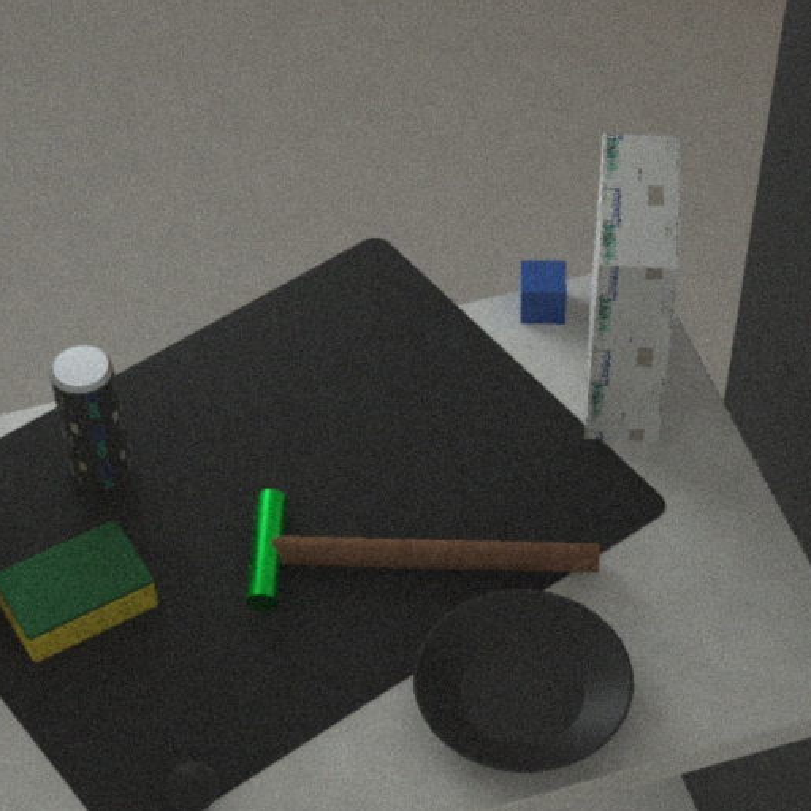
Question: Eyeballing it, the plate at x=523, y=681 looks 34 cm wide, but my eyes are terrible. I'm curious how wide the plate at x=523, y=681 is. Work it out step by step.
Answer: Depth ≈ 169.8 cm
Endpoints: (414, 681), (632, 681)
Size in pixels = 632 - 414 = 218 px
Focal length ≈ 2120 px
Physical size = depth × size in pixels / focal length = 169.8 × 218 / 2120 = 17.5 cm
